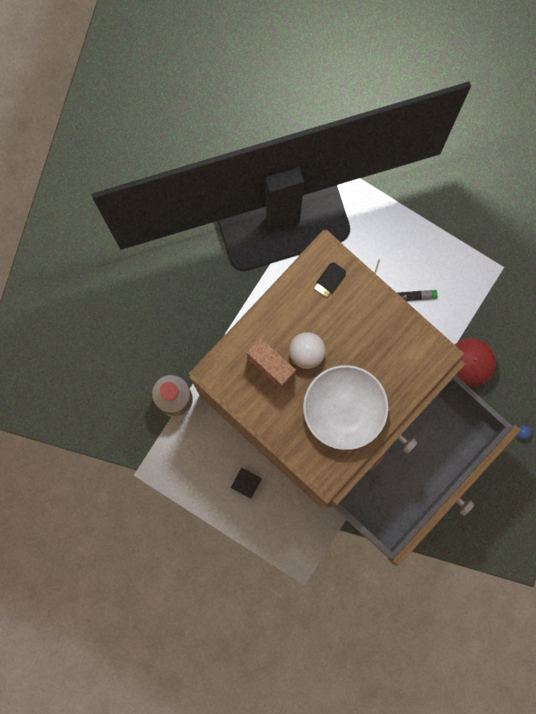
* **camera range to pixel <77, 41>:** 3.3 metres
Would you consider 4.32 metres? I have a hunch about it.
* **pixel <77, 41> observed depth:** 3.3 metres
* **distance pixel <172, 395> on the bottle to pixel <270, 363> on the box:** 0.29 metres
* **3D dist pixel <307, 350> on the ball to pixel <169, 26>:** 0.77 metres
